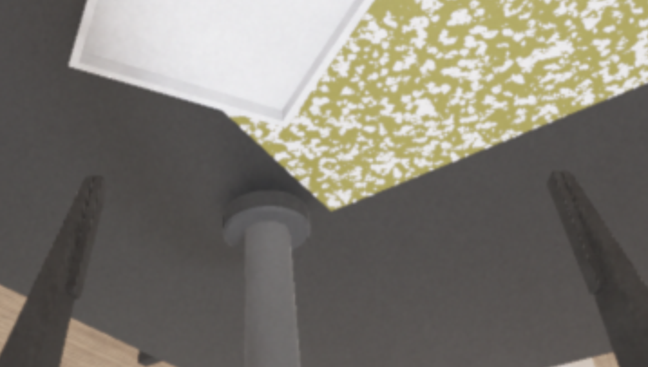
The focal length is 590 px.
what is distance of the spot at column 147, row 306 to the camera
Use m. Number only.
0.753
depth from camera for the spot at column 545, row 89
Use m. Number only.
0.507
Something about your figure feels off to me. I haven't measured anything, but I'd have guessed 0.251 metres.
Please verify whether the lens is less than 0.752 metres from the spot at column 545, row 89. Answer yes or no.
Yes.
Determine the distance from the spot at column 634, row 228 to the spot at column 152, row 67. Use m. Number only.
0.57
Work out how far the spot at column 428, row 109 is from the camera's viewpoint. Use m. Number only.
0.511
